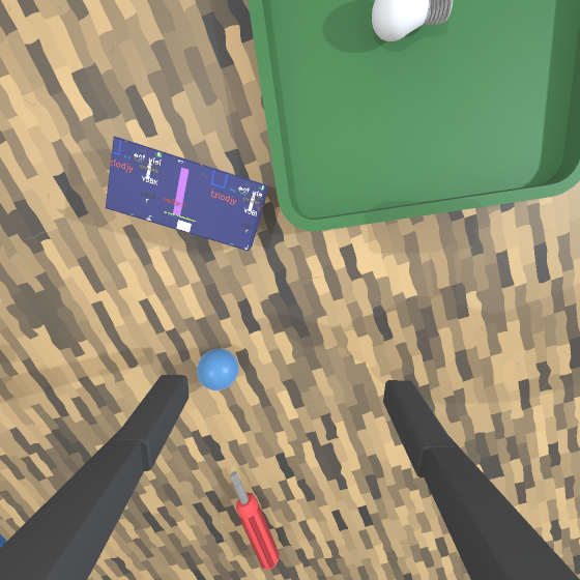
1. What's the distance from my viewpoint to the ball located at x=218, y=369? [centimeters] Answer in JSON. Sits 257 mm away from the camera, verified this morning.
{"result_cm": 25.7}
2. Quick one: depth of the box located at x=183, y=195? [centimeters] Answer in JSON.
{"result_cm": 21.3}
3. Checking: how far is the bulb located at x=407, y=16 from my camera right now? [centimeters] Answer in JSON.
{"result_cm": 18.6}
